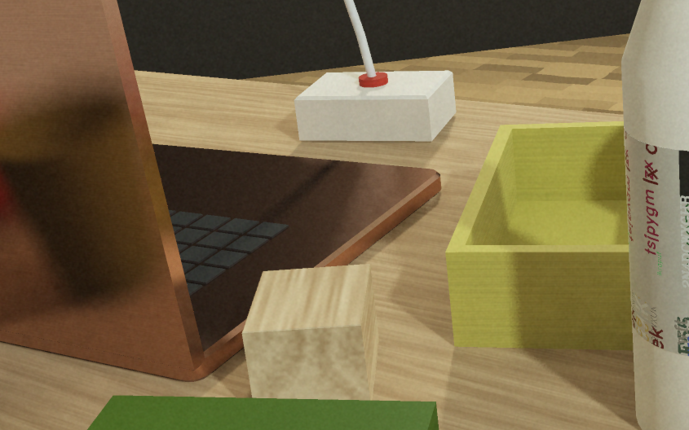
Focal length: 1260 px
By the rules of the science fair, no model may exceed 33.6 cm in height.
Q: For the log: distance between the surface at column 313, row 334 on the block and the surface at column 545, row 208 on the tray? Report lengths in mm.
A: Roughly 217 mm.
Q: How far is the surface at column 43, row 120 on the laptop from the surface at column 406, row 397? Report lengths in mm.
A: Roughly 185 mm.
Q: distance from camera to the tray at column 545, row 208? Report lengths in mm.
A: Roughly 669 mm.
